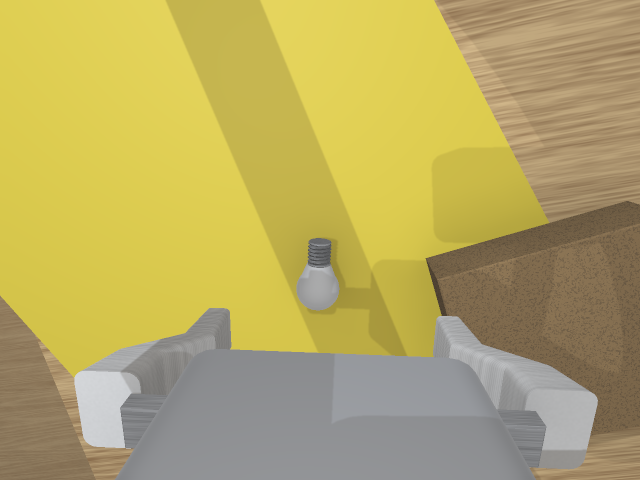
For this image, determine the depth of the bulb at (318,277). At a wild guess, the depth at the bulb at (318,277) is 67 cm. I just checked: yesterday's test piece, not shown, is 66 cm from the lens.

24 cm.

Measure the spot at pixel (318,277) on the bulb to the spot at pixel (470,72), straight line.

About 14 cm.

